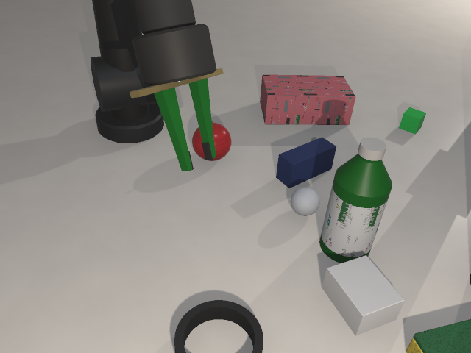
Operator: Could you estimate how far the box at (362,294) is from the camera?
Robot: 495 millimetres
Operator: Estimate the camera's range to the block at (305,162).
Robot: 690 millimetres
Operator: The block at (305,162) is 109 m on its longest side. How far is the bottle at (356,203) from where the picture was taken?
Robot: 518 millimetres
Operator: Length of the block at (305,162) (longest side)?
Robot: That 109 m doesn't fit this picture. I'd estimate 109 millimetres.
